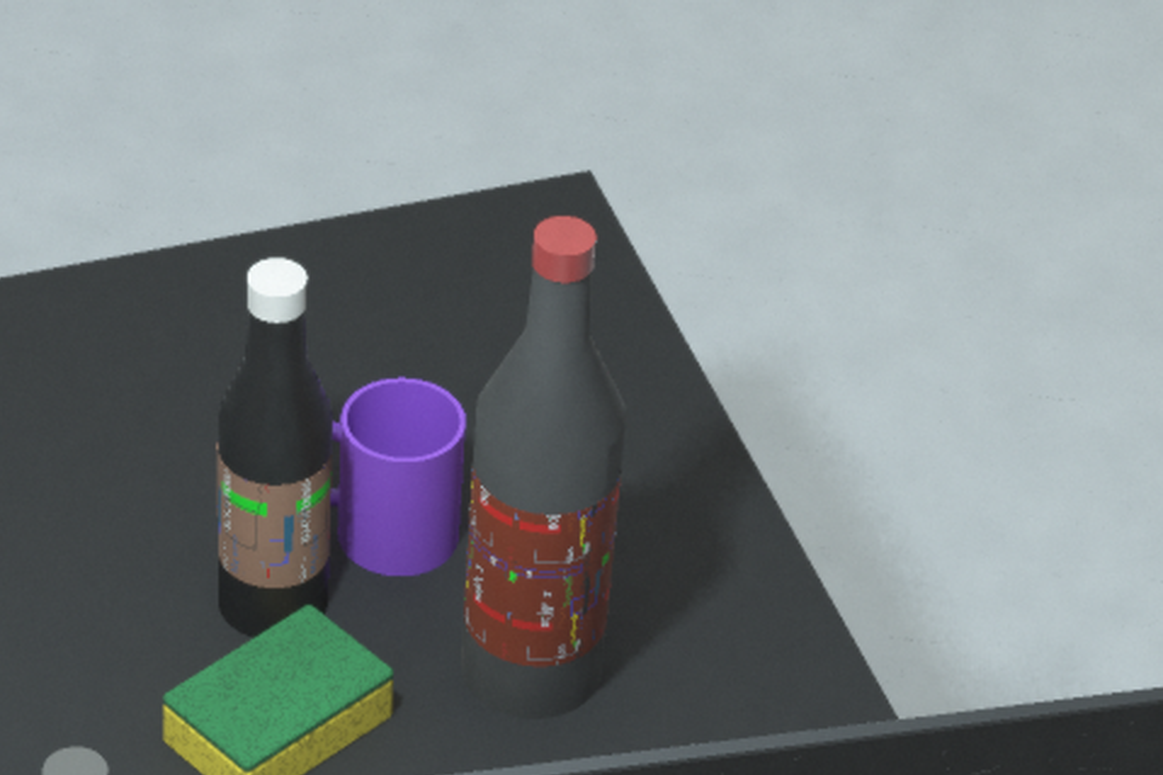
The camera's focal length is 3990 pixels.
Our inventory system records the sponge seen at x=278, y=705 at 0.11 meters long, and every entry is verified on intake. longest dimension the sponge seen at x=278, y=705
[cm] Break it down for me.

Real size ≈ 11.0 cm (your figure)
Answer: 11.0 cm
